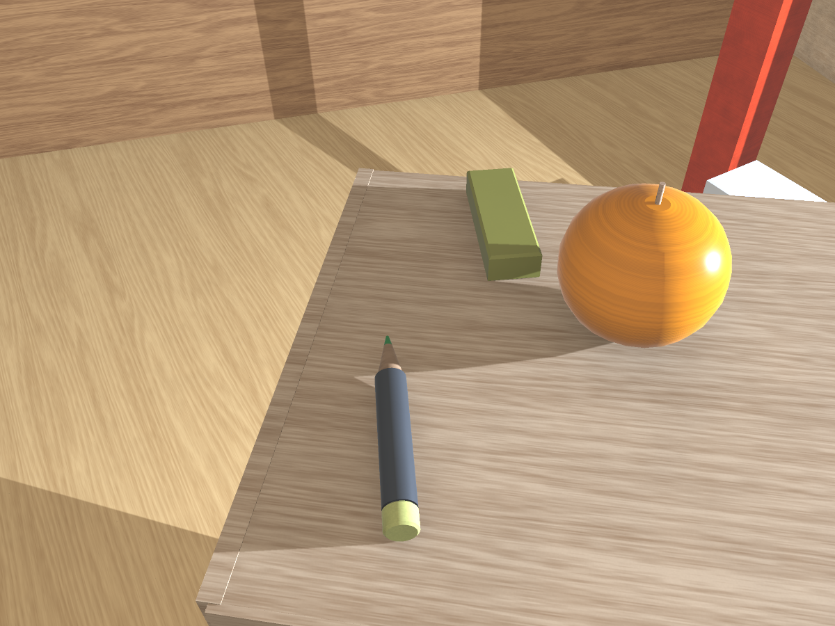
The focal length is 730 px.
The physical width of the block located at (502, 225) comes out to 1.2 inches.
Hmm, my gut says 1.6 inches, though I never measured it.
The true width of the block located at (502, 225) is 1.2 inches.
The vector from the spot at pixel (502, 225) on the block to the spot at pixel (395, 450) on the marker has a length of 6 inches.
